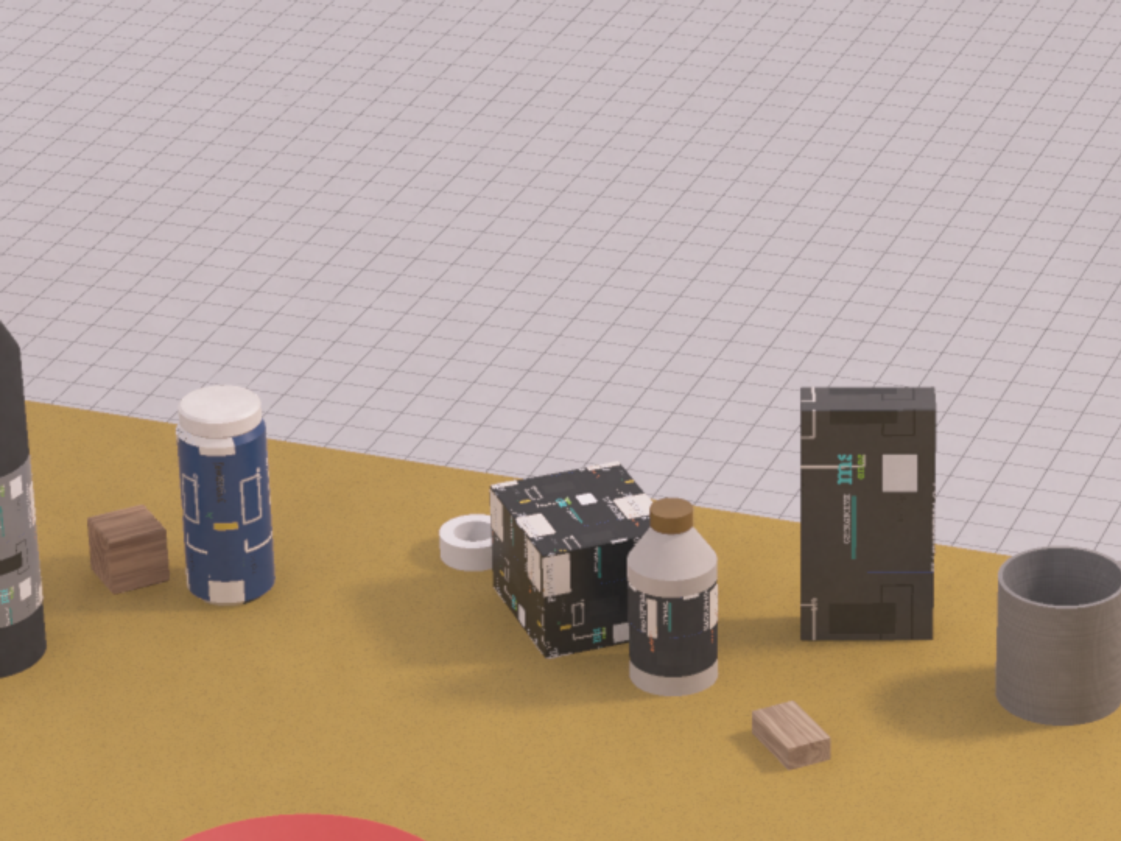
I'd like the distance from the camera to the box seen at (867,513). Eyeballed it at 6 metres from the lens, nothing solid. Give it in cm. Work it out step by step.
Actual size ≈ 9.3 cm
Endpoints: (801, 513), (934, 513)
Apparent size = 934 − 801 = 133 px
Focal length ≈ 4520 px
Depth = focal length × actual size ÷ apparent size = 4520 × 9.3 ÷ 133 = 316.1 cm
